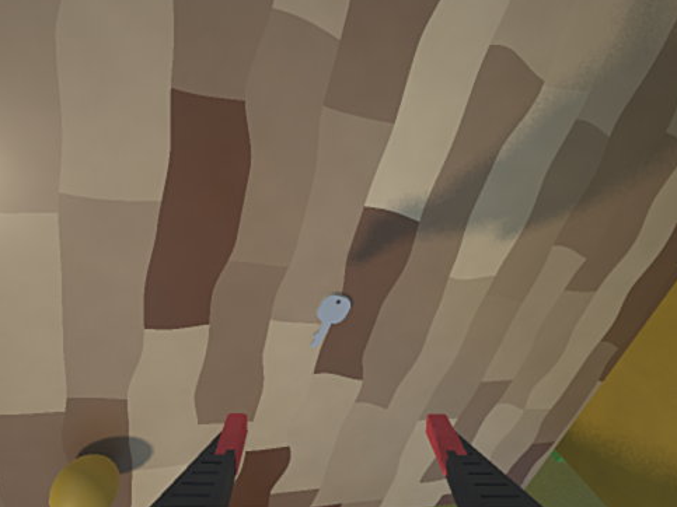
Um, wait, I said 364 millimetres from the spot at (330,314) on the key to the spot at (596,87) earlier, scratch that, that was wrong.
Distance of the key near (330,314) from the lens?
275 millimetres
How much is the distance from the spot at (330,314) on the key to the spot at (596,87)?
237 millimetres
